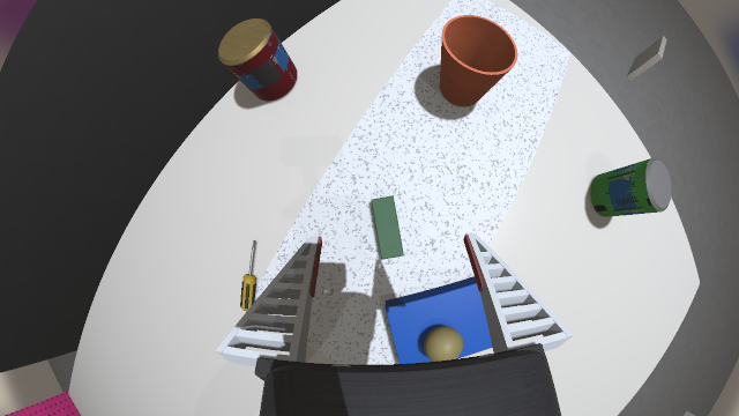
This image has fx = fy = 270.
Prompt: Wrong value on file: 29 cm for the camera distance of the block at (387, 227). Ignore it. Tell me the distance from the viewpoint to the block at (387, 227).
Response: About 30.8 cm.

